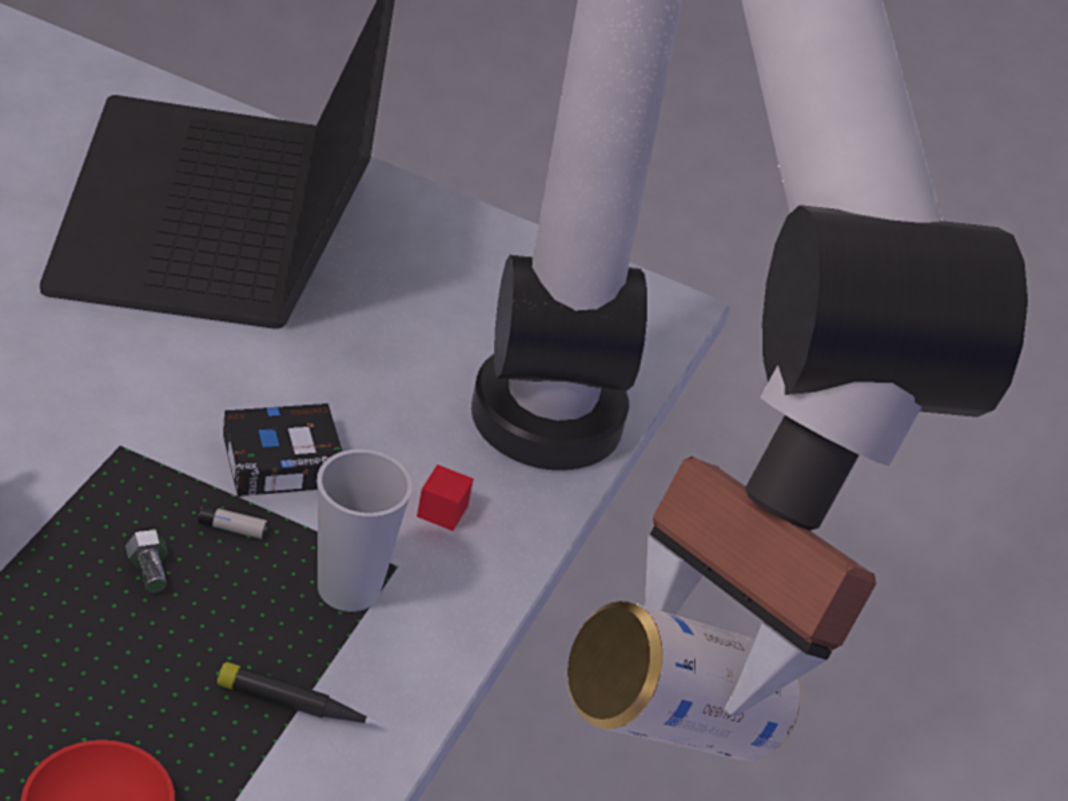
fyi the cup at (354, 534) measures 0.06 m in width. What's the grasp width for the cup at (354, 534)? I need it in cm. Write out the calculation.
Real size: about 6.0 cm (from the question)
Answer: 6.0 cm
